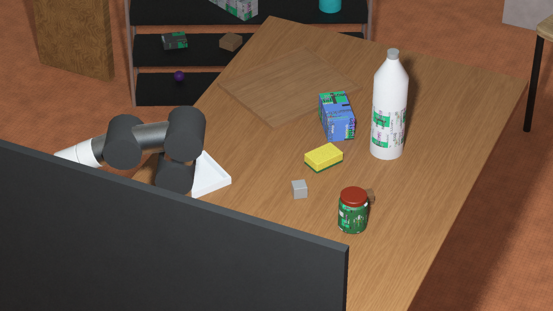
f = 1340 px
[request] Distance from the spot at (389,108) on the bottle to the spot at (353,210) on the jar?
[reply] 32 centimetres
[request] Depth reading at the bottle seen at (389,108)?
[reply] 339 centimetres
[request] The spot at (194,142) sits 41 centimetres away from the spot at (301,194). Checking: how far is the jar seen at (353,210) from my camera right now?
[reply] 325 centimetres
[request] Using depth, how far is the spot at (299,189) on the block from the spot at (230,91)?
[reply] 50 centimetres
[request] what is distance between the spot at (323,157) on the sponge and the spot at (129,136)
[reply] 59 centimetres
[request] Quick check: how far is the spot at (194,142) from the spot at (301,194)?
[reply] 41 centimetres
